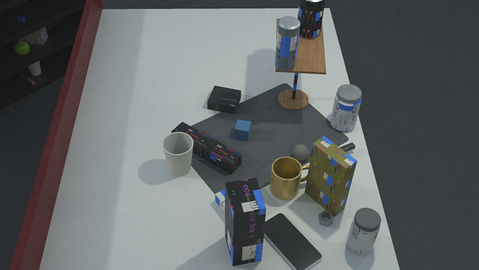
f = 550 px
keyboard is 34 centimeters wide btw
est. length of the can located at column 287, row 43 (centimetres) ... 14
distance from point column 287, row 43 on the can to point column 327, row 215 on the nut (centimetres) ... 42
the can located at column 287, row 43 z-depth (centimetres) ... 131
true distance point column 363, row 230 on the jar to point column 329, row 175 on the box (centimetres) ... 14
